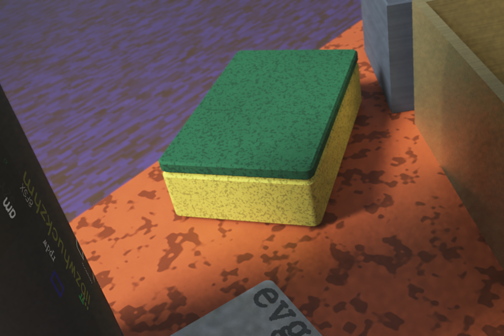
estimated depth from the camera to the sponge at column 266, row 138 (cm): 25.6
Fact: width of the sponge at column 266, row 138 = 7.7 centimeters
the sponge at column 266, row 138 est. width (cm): 7.7
